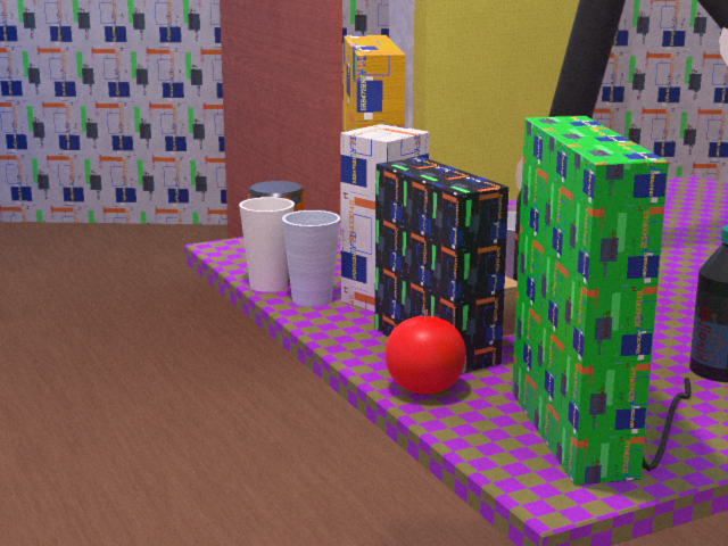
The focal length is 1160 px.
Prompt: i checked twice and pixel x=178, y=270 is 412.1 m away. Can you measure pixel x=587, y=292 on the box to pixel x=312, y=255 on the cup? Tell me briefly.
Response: About 50.6 cm.

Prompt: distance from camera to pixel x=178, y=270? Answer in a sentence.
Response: That 412.1 m doesn't fit this picture. I'd estimate 412.1 cm.

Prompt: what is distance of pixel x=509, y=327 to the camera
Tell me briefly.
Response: Approximately 131.3 cm.

